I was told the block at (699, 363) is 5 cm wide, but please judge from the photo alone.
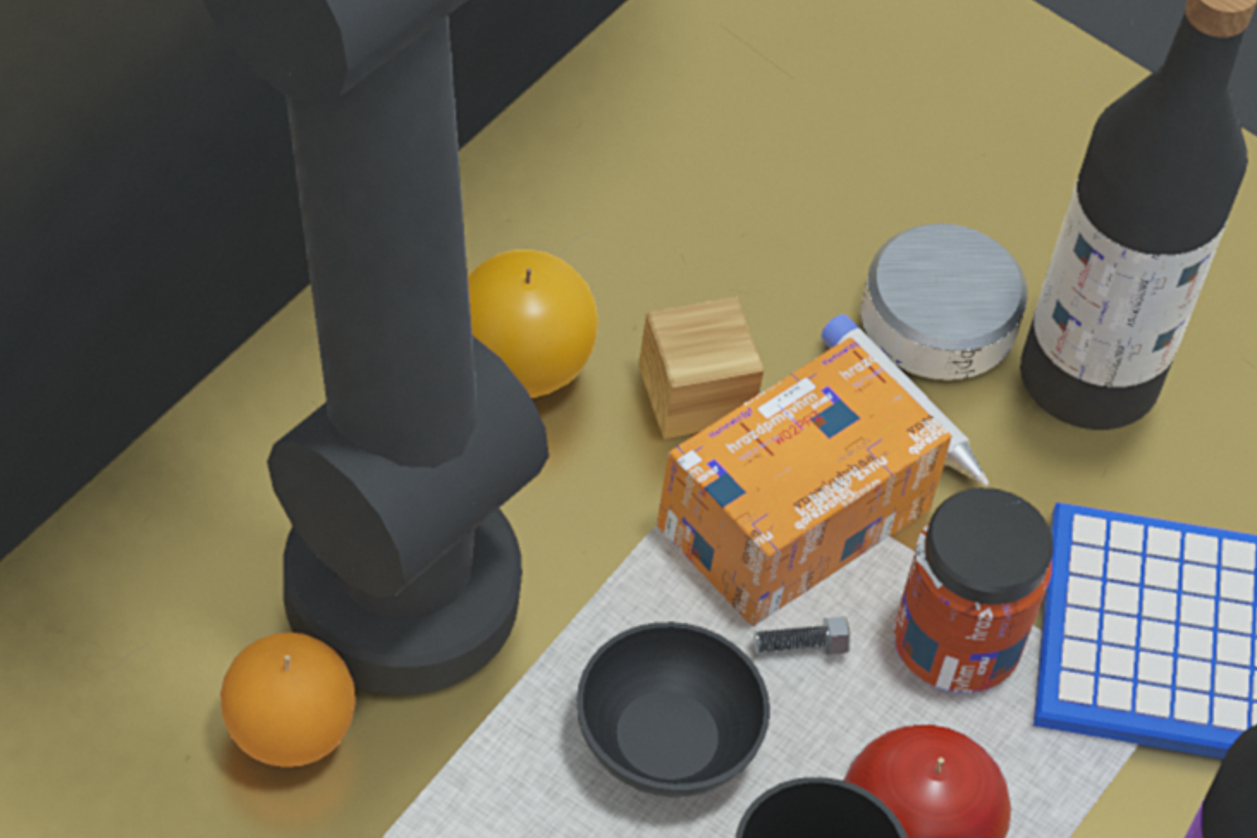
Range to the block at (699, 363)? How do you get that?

Real size ~ 6.1 cm
Edges: (644, 381), (753, 344)
Apparent size = sqrt((753 - 644)**2 + (381 - 344)**2) = 115 px
Focal length ~ 3250 px
Distance from the camera = focal length * real size / apparent size = 3250 * 6.1 / 115 = 172.4 cm
